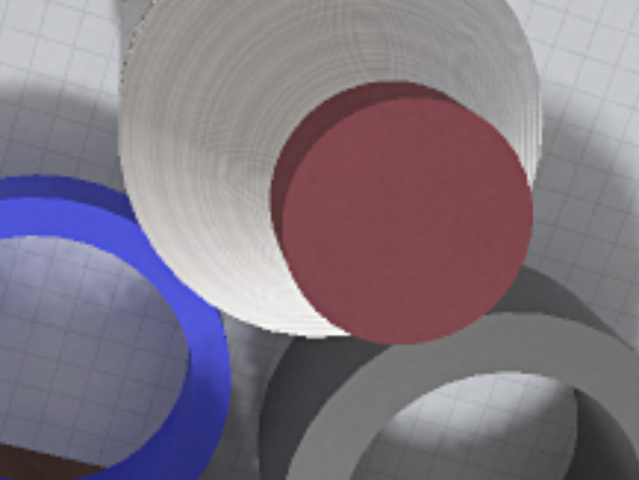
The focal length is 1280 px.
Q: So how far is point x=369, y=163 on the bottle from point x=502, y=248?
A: 1.9 cm.
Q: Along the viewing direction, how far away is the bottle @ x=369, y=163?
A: 14.8 cm.
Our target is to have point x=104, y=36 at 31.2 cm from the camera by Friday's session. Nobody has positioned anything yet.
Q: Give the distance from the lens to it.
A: 31.4 cm.
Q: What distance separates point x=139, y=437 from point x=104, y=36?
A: 10.8 cm.
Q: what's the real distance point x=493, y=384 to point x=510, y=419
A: 1.2 cm.
